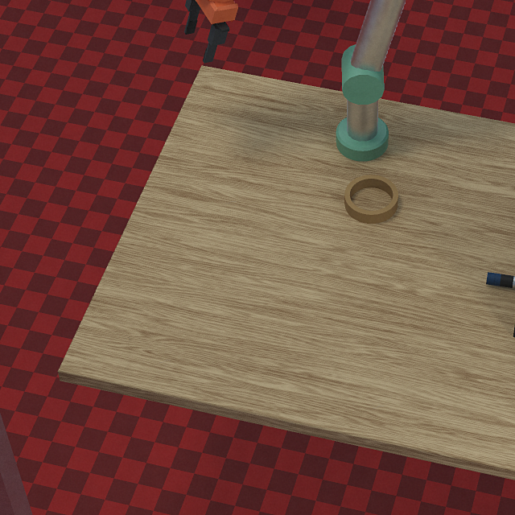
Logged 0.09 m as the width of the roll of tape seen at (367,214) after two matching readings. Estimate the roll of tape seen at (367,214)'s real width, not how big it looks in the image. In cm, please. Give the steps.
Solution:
Real span = 9.0 cm (given)
There's nothing to calculate: the width is 9.0 cm.
